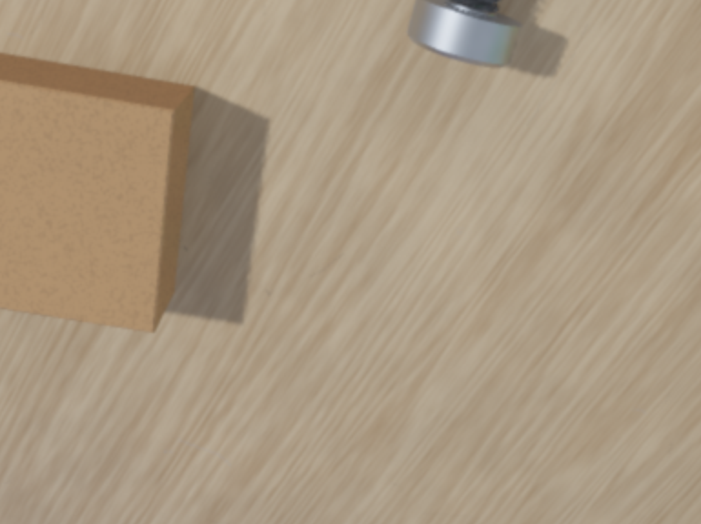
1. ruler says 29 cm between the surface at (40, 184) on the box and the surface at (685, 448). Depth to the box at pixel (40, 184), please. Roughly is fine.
Approx. 37 cm.
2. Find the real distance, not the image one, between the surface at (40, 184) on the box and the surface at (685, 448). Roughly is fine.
29 cm.
